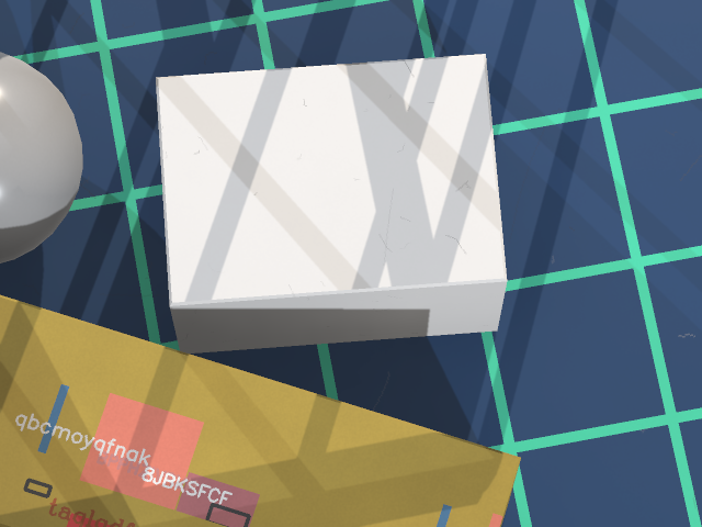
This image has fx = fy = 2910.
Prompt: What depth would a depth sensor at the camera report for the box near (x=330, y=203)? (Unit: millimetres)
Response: 859

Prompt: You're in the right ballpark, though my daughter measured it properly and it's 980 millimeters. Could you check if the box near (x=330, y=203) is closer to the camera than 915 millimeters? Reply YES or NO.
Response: NO

